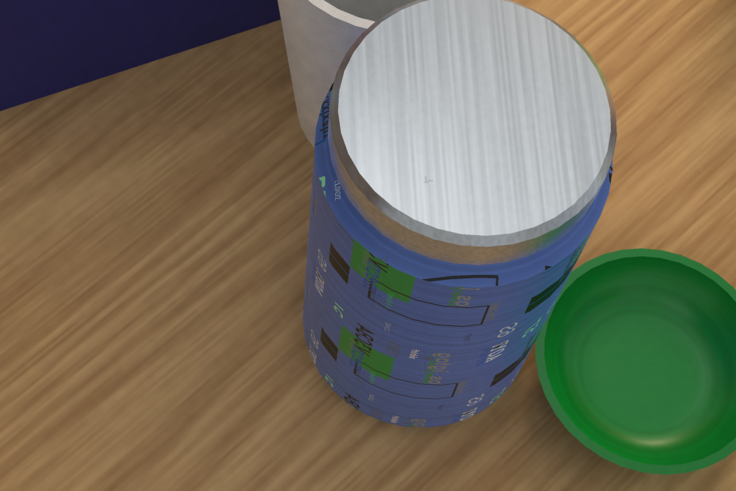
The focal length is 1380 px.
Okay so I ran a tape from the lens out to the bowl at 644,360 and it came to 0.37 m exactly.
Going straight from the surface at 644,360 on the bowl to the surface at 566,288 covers 0.03 m.
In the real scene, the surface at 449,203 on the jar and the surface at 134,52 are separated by 0.16 m, point to point.
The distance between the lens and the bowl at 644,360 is 0.37 m.
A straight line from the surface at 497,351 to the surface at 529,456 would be 0.06 m long.
